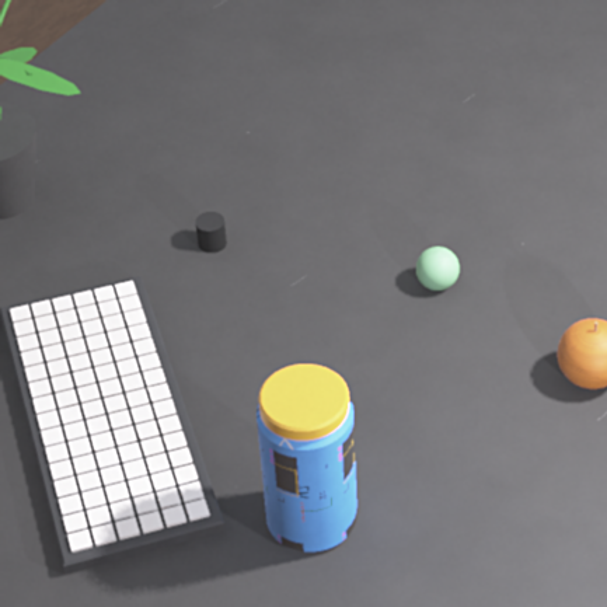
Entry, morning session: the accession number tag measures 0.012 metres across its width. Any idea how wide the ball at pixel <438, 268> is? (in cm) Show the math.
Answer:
Depth ≈ 154.7 cm
Edges: (417, 268), (459, 268)
Apparent size = 459 - 417 = 42 px
Focal length ≈ 1700 px
Physical size = depth * apparent size / focal length = 154.7 * 42 / 1700 = 3.8 cm
